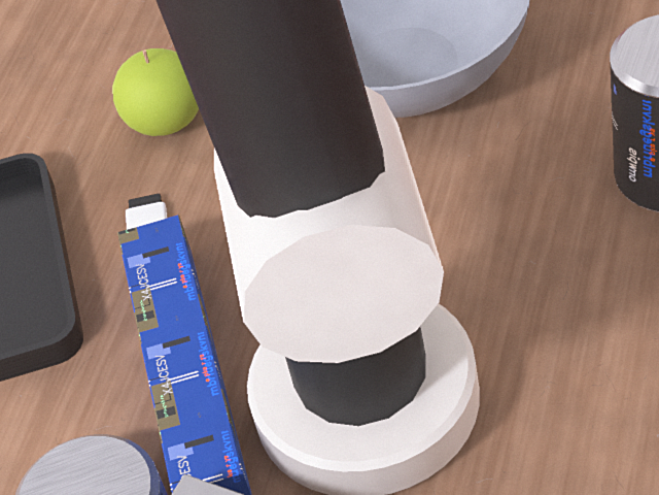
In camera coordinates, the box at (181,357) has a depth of 38.6 in.
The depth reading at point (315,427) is 36.8 in.
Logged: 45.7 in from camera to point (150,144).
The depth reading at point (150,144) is 45.7 in.
